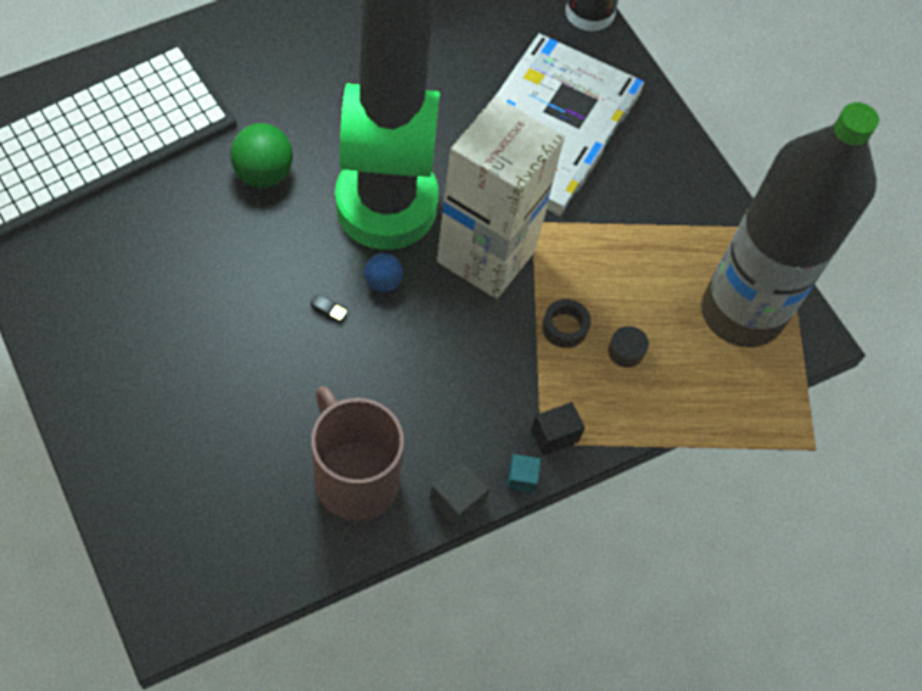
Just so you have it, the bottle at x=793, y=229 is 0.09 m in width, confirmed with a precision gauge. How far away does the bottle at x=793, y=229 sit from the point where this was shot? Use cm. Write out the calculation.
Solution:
Actual span = 9.0 cm (as stated)
Endpoints: (756, 195), (836, 250)
Apparent span = sqrt((836 - 756)^2 + (250 - 195)^2) = 97 px
Focal length ≈ 1200 px
Distance from the camera = focal length * actual span / apparent span = 1200 * 9.0 / 97 = 111.3 cm
